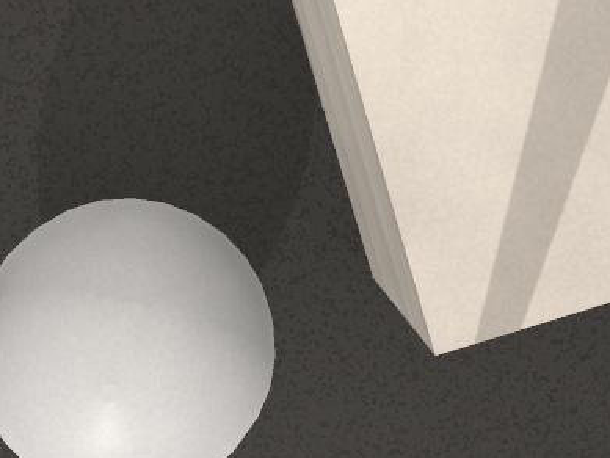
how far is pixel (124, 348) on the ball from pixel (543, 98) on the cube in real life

76 mm

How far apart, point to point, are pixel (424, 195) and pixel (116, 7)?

88 mm

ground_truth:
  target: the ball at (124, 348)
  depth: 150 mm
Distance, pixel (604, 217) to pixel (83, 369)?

85 mm

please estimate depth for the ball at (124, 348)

150 mm

